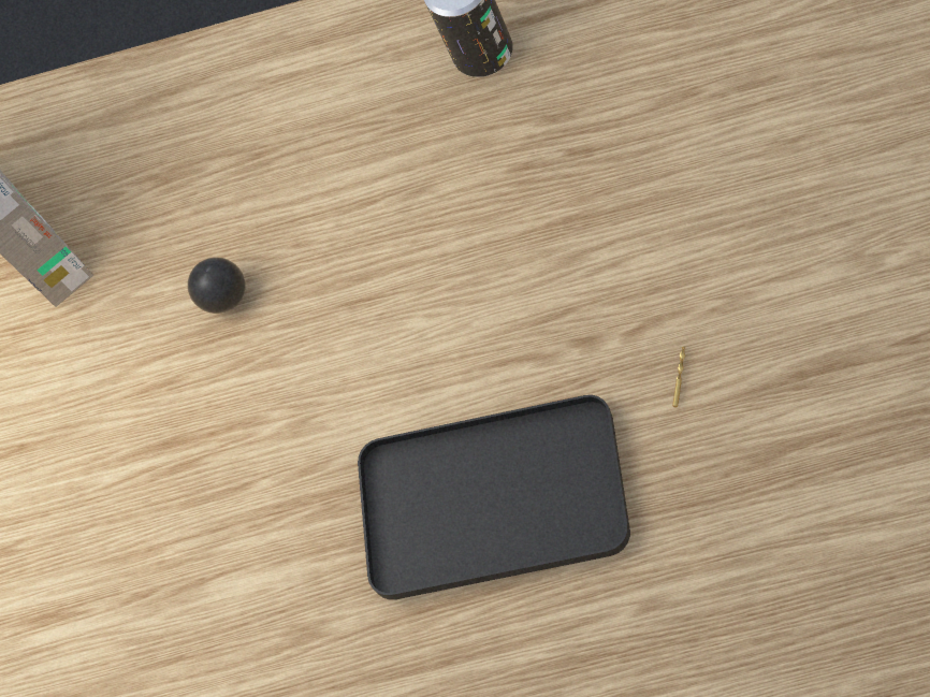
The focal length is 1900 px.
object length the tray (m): 0.25
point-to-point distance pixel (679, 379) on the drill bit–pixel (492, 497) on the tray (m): 0.21
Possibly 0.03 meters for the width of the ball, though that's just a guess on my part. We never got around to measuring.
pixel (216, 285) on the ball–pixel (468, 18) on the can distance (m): 0.36
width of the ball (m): 0.05
